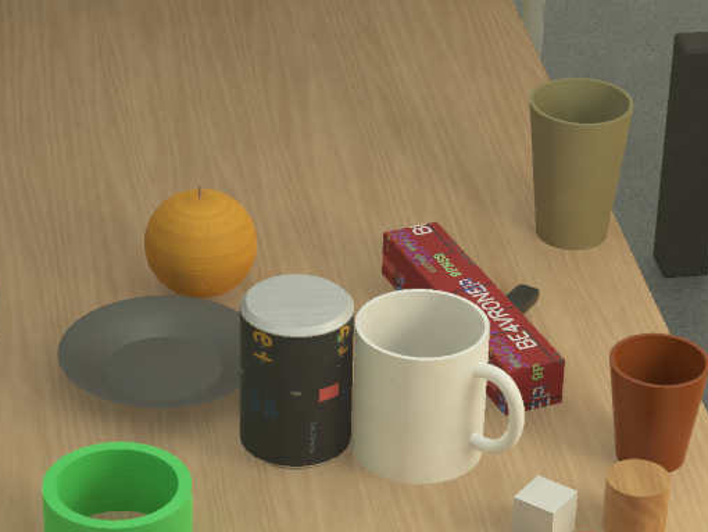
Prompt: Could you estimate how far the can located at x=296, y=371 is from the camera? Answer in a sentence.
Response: The camera sees the can located at x=296, y=371 at a depth of 1.67 m.

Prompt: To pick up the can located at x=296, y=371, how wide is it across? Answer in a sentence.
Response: The physical width of the can located at x=296, y=371 comes out to 0.07 m.

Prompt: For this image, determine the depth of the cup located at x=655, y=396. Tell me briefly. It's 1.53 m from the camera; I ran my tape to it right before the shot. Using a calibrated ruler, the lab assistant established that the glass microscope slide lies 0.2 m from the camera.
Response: The depth of the cup located at x=655, y=396 is 1.53 m.

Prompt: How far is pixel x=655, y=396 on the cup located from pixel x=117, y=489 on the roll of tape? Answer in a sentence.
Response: The segment joining pixel x=655, y=396 on the cup and pixel x=117, y=489 on the roll of tape has a length of 0.32 m.

